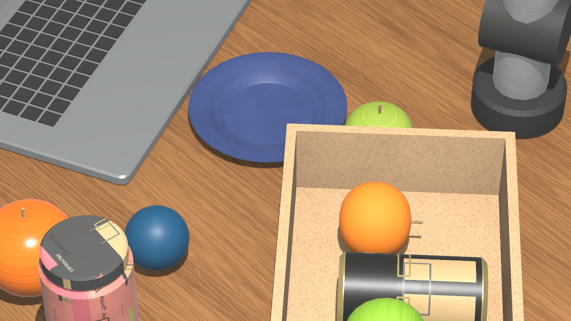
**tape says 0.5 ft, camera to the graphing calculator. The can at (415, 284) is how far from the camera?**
Around 4.7 ft

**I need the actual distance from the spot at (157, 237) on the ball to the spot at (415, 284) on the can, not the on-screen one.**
Around 0.7 ft

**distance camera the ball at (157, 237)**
Around 4.9 ft

